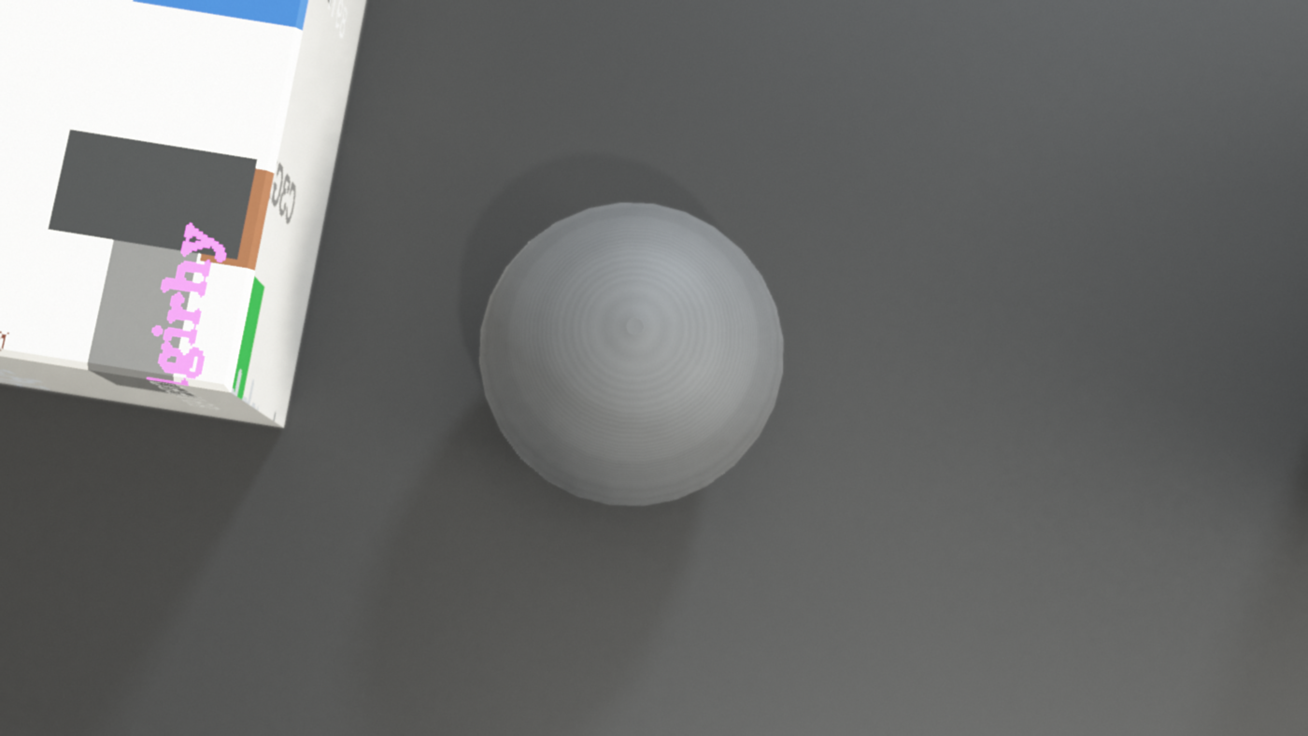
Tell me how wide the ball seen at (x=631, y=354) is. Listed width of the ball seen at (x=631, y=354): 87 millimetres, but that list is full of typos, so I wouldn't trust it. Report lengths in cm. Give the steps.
Depth ≈ 21.2 cm
Edge pixels: (516, 256), (745, 451)
Apparent span = √((745 − 516)² + (451 − 256)²) = 301 px
Focal length ≈ 1680 px
Physical span = depth × apparent span ÷ focal length = 21.2 × 301 ÷ 1680 = 3.8 cm
